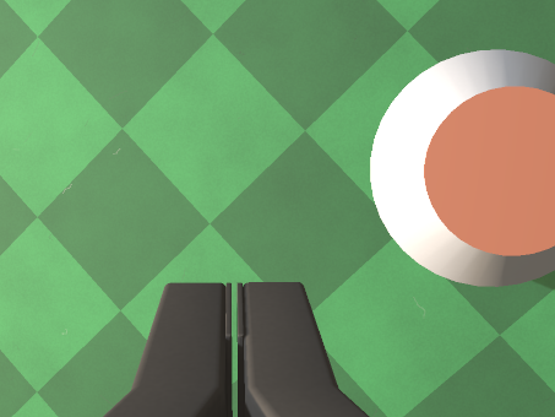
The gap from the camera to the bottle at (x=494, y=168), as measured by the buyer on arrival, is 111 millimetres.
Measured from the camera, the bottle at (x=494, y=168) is 111 millimetres away.
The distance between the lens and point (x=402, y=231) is 140 millimetres.
